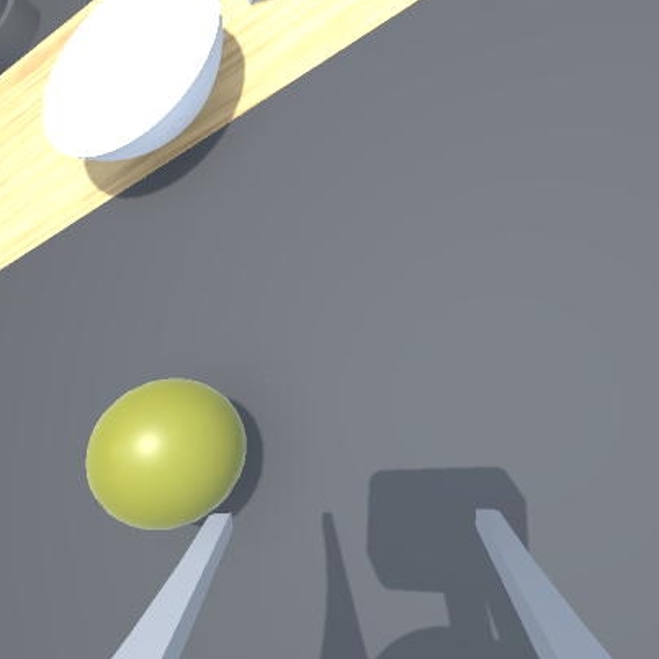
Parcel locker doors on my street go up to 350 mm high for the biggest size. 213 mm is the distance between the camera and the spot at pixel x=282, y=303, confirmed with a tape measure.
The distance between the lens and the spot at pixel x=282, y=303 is 213 mm.
